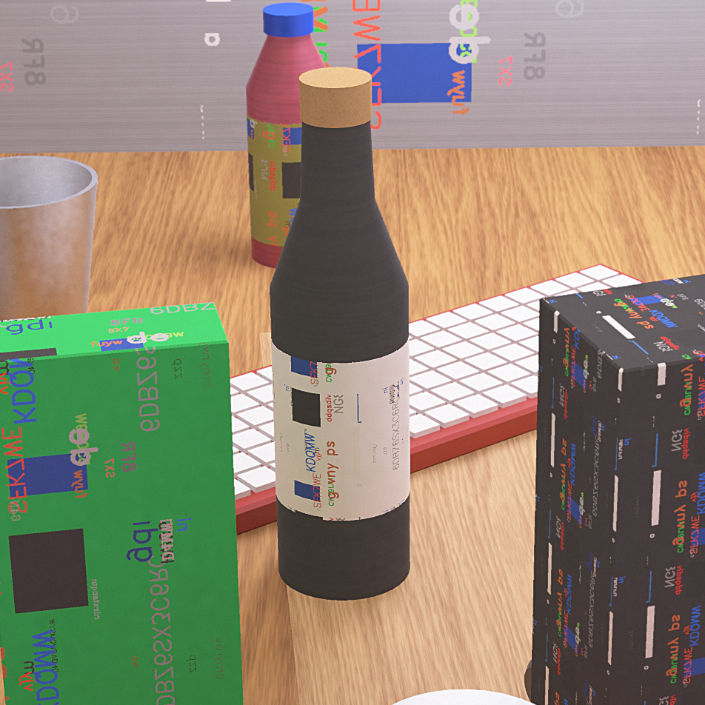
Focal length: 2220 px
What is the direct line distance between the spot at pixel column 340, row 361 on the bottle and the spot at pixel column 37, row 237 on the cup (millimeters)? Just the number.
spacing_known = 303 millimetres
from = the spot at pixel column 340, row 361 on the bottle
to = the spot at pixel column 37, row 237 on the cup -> 303
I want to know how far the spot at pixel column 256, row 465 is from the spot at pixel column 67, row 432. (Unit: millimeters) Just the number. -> 272
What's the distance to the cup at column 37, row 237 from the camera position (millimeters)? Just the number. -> 1181
